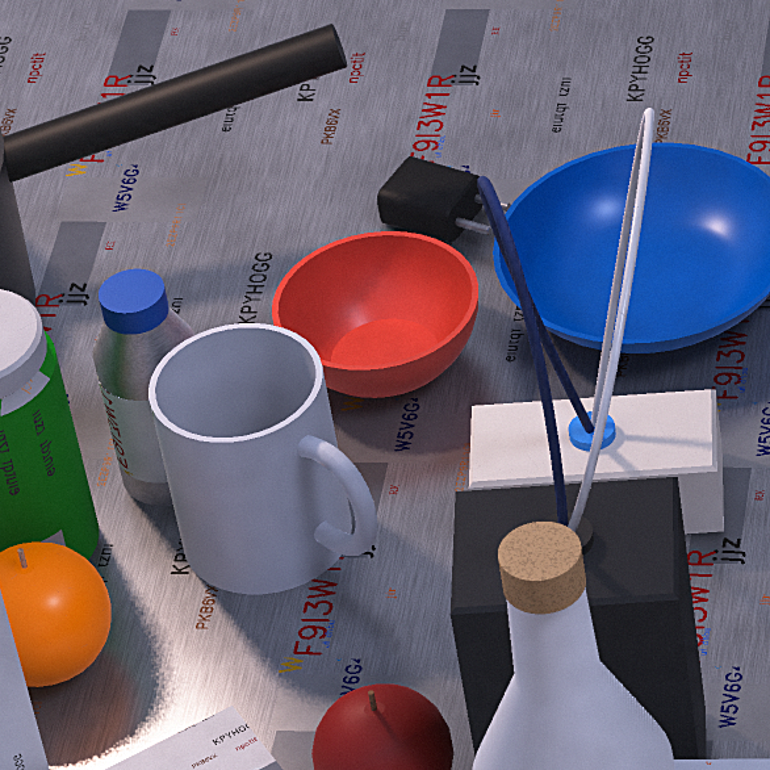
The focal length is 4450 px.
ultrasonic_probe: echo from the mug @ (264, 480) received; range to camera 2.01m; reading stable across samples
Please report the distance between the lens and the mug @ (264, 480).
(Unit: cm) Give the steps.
Distance ≈ 201.0 cm (from the question)
No estimate is needed, so the answer is 201.0 cm.
